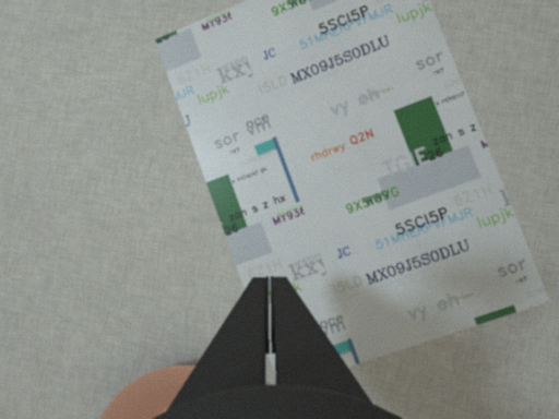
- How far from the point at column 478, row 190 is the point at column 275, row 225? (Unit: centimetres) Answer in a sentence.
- That's roughly 15.4 cm.
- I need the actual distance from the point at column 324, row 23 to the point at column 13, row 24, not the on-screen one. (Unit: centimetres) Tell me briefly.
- About 26.2 cm apart.
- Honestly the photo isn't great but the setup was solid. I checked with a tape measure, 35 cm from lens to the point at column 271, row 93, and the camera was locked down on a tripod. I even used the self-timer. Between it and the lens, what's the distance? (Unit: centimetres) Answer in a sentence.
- No need to estimate: it's 35 cm.
